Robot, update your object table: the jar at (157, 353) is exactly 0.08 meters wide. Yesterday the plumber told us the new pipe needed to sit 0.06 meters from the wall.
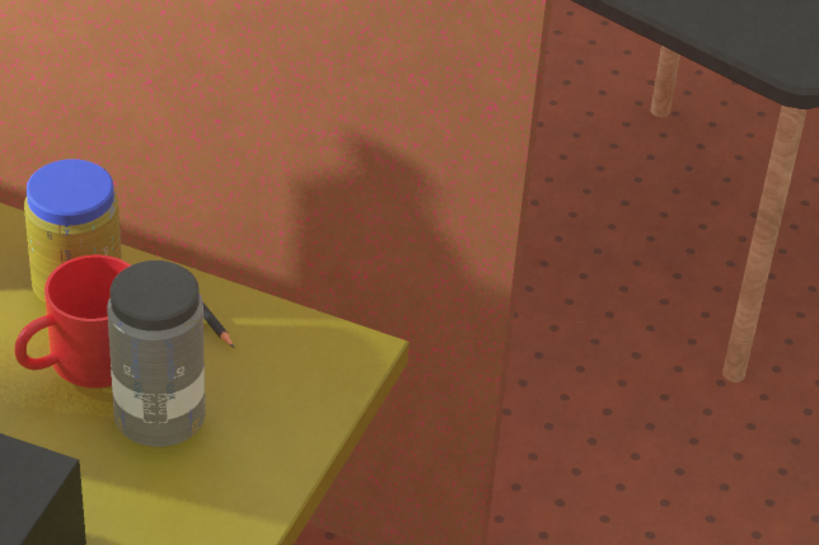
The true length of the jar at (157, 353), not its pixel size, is 0.17 meters.
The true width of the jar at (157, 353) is 0.08 meters.
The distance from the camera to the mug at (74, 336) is 1.86 meters.
